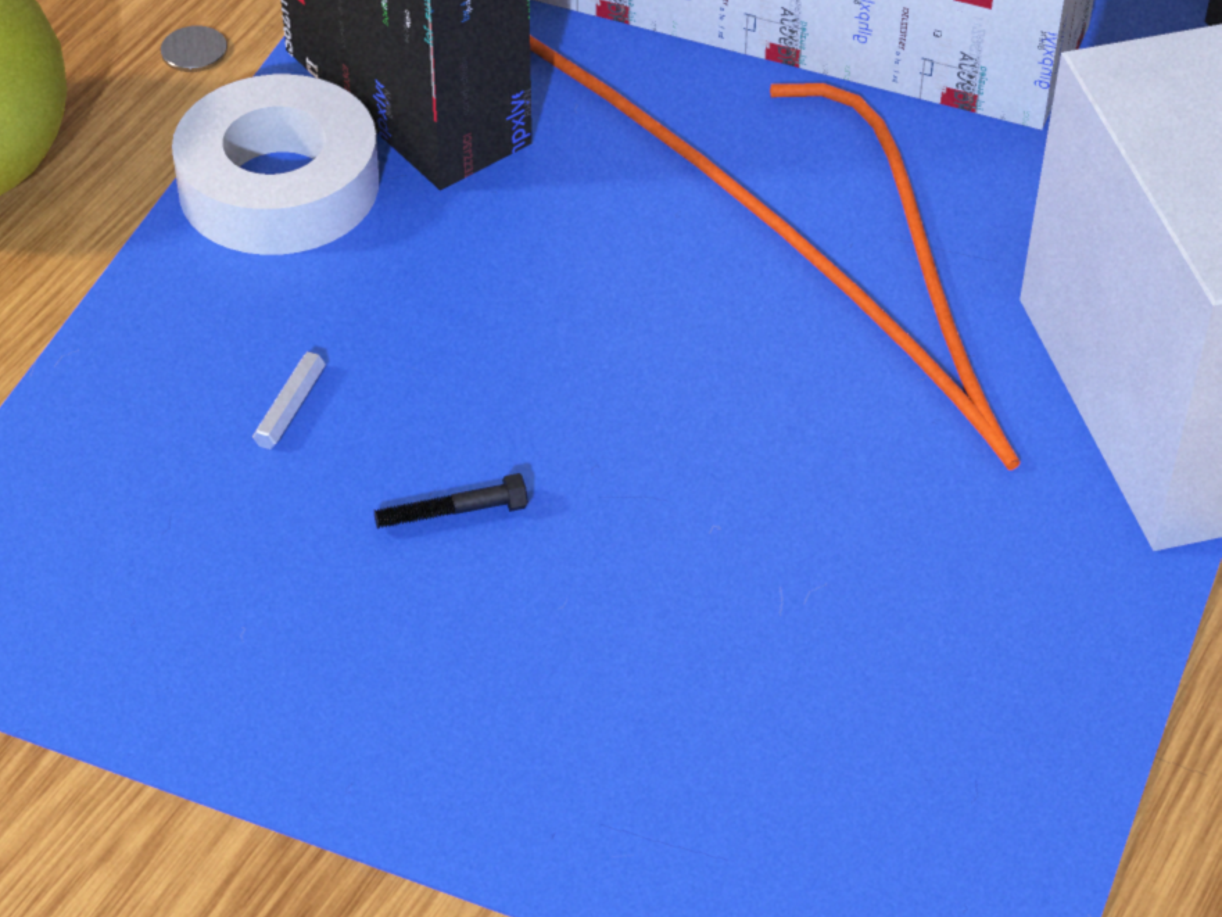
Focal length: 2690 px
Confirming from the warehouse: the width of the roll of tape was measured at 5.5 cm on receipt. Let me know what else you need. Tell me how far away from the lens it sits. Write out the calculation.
Actual size = 5.5 cm, as given
Edges: (176, 174), (376, 154)
Size in pixels = sqrt((376 - 176)^2 + (174 - 154)^2) = 201 px
Depth = focal length * actual size / size in pixels = 2690 * 5.5 / 201 = 73.6 cm
